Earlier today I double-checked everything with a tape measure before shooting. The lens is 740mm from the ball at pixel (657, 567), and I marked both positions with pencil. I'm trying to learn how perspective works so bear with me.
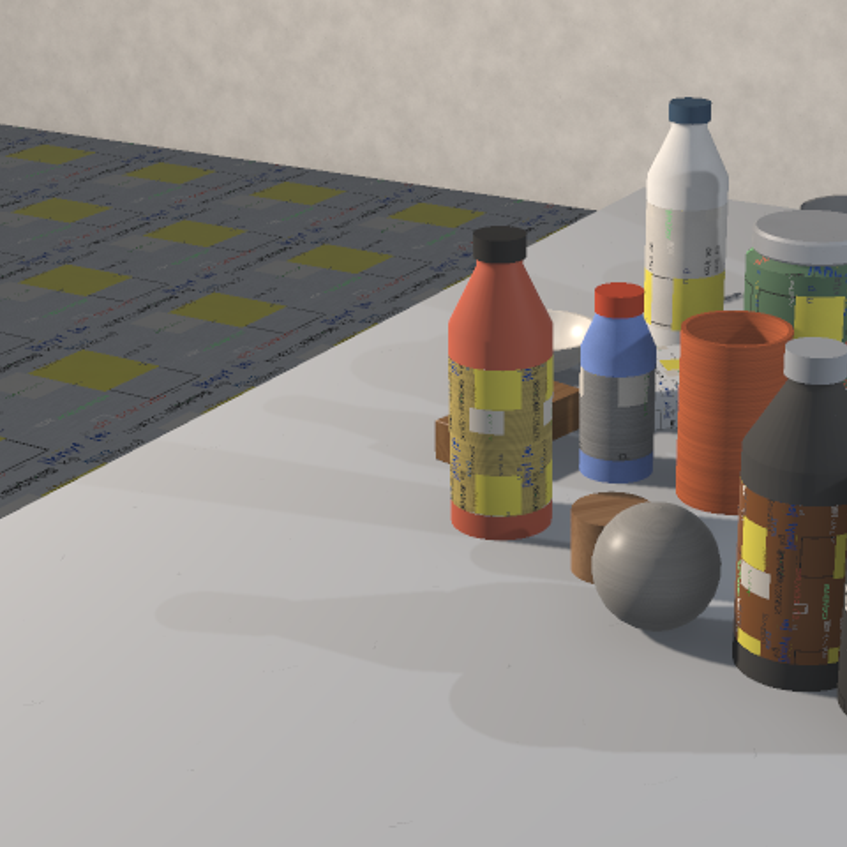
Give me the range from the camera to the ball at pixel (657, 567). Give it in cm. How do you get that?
Distance from the camera ≈ 74.0 cm (from the question)
No estimate is needed, so the answer is 74.0 cm.
